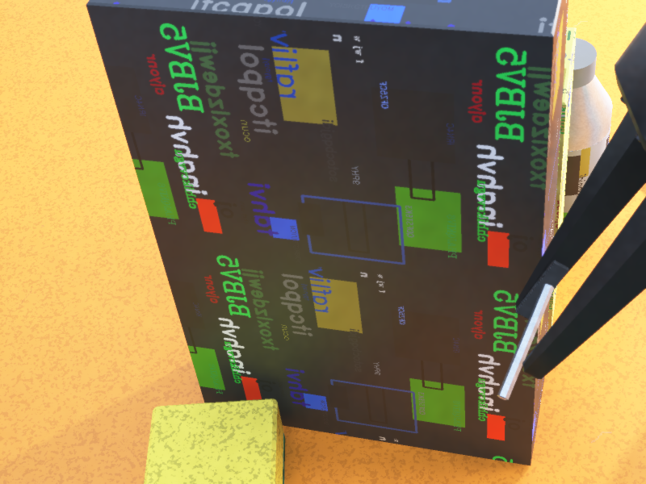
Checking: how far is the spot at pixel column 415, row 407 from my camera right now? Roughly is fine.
57 cm
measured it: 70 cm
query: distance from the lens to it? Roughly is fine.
70 cm
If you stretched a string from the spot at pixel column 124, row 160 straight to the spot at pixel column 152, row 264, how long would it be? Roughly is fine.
13 cm
